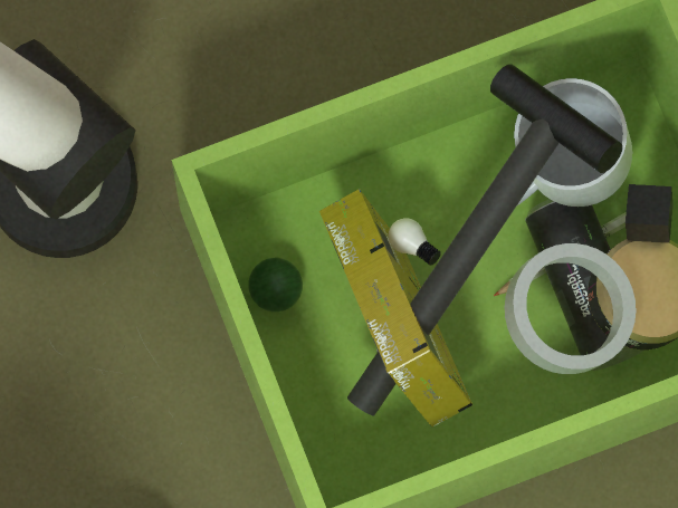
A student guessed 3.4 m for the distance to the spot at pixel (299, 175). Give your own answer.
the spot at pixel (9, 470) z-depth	2.68 m.
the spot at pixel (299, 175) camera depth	2.71 m.
